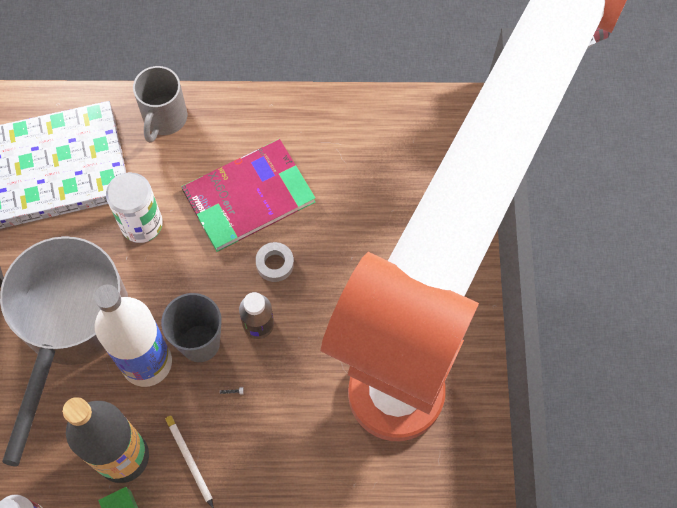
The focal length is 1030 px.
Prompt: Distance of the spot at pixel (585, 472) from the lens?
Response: The camera is 2.324 m from the spot at pixel (585, 472).

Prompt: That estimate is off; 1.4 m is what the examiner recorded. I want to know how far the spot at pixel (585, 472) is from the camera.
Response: 1.4 m from the camera.

